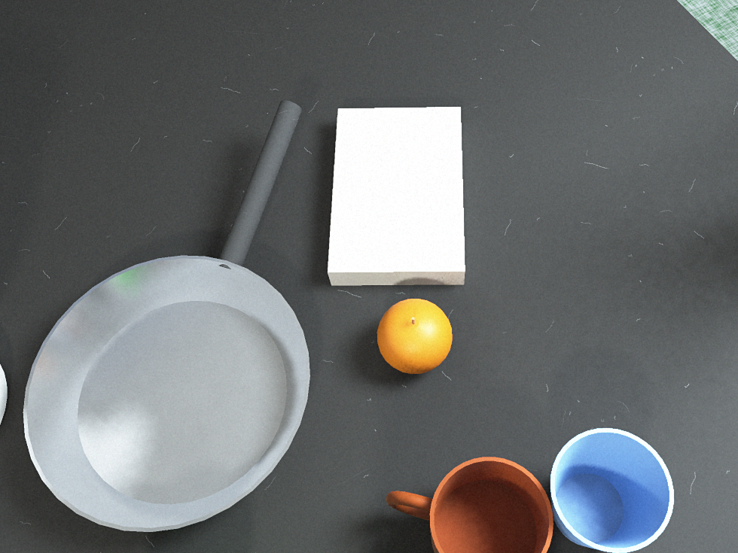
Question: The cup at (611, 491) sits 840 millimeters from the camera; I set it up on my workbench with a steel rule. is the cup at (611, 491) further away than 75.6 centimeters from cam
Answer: yes

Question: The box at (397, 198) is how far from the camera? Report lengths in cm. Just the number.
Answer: 99.1

